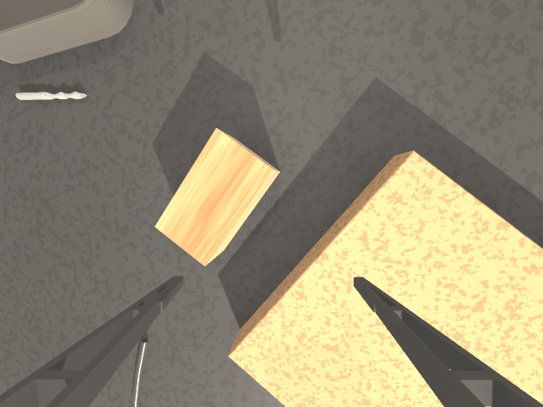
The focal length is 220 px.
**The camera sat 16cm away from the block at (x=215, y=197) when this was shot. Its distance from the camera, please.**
16cm

